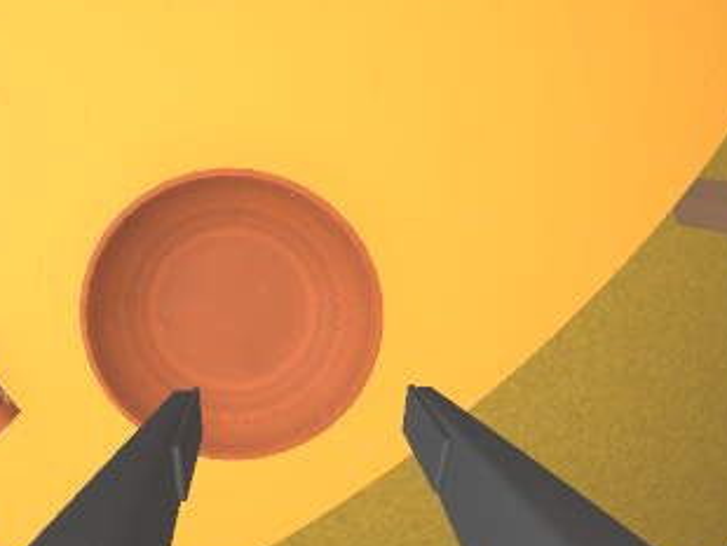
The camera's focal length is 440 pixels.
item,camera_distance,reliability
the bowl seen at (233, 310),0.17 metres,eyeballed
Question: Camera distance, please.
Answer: 0.199 metres

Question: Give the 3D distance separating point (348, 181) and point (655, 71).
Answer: 0.233 metres

